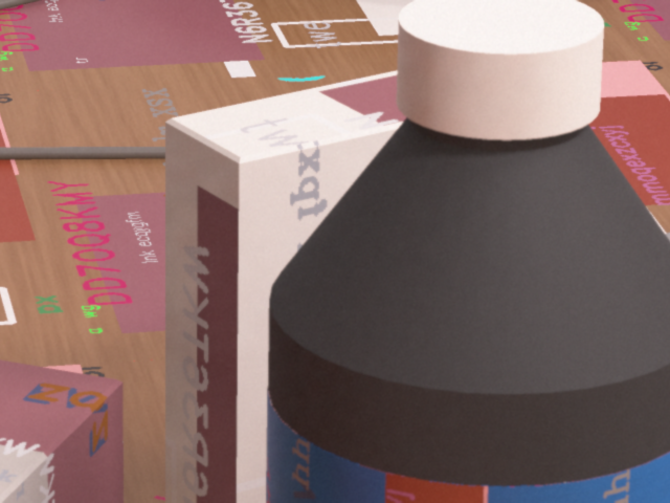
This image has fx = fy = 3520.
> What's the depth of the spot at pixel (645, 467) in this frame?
The depth is 51.3 centimetres.
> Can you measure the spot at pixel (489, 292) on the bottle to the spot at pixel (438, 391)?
About 1.6 centimetres.
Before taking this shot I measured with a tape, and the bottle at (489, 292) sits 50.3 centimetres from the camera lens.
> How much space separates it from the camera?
It's 50.3 centimetres.
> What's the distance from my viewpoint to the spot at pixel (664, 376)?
It's 51 centimetres away.
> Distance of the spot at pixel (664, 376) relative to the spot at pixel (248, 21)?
It comes to 47.1 centimetres.
